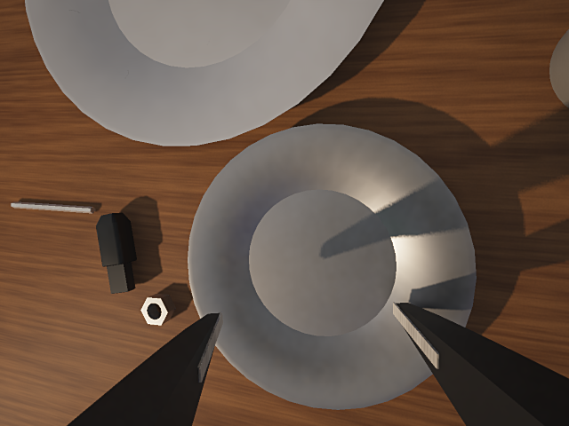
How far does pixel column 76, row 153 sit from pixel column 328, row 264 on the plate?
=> 18.1 cm
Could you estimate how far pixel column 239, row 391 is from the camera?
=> 17.3 cm
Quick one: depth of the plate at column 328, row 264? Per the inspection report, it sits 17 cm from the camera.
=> 17 cm
